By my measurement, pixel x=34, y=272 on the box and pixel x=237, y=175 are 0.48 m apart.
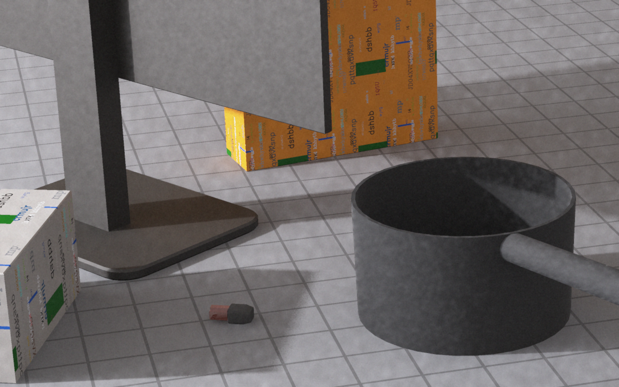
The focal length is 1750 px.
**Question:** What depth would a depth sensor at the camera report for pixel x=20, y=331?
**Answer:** 1.59 m.

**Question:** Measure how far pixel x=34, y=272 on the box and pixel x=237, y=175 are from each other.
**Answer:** 0.48 m.

